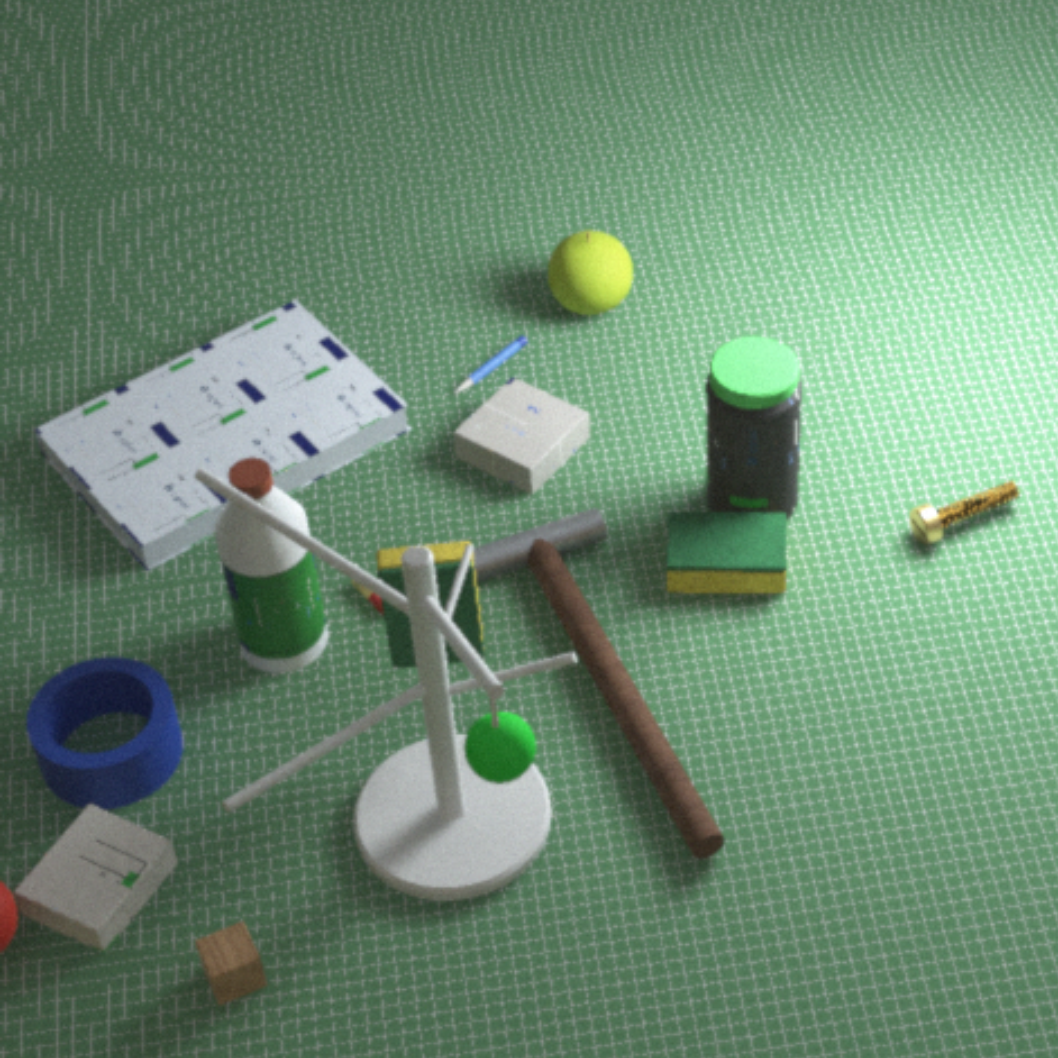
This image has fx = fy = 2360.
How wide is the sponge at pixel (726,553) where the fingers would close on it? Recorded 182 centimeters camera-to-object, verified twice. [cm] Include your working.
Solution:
Depth = 182.0 cm (from the question)
Edges: (726, 513), (726, 591)
Apparent size = 591 - 513 = 78 px
Real size = depth * apparent size / focal length = 182.0 * 78 / 2360 = 6.0 cm
